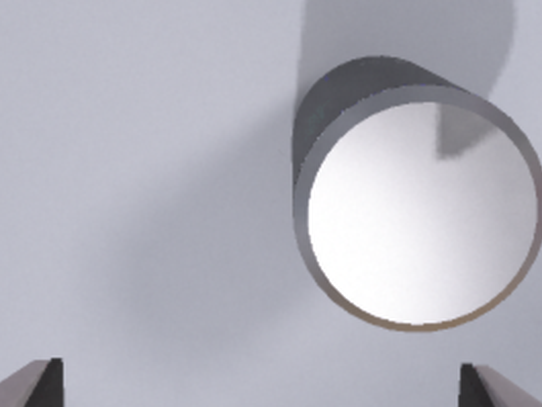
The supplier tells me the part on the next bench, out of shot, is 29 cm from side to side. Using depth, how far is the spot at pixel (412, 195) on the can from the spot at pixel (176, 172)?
14.5 cm
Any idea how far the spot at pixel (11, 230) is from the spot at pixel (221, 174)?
8.8 cm
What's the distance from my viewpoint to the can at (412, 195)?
21.6 cm
